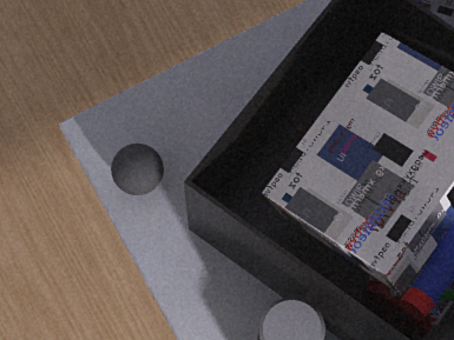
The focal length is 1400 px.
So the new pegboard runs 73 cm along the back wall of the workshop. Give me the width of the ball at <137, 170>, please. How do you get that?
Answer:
Depth ≈ 150.0 cm
Opposite edges: (119, 151), (155, 186)
Size in pixels = √((155 - 119)² + (186 - 151)²) = 50 px
Physical size = depth × size in pixels / focal length = 150.0 × 50 / 1400 = 5.4 cm
